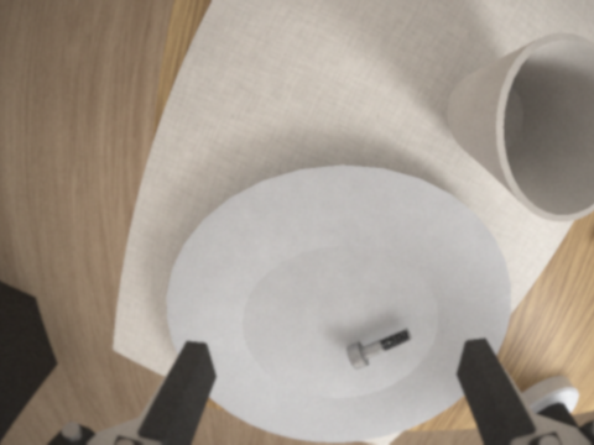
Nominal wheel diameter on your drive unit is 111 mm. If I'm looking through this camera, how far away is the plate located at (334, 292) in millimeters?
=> 213 mm.
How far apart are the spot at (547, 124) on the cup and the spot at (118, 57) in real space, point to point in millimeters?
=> 1004 mm.
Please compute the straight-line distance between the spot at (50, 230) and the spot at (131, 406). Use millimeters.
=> 903 mm.
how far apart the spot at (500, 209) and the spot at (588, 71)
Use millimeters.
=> 111 mm.
